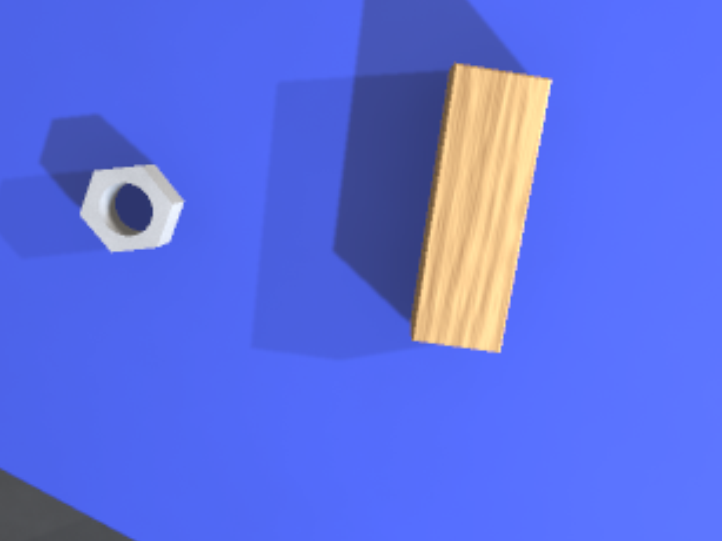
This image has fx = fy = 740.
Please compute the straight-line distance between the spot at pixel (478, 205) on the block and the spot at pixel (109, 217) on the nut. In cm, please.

14.9cm

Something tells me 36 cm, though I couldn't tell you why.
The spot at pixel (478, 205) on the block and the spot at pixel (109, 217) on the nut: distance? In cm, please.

14.9cm

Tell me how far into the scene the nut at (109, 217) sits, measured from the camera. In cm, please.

31.3cm

